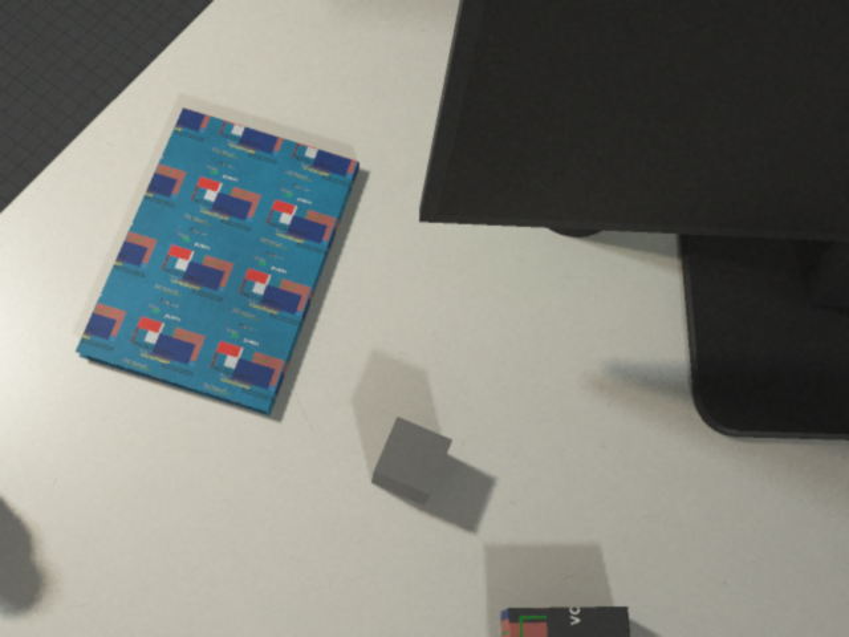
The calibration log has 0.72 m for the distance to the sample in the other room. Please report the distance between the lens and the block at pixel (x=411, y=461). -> Around 0.614 m.
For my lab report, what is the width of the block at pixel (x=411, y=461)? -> Roughly 0.034 m.
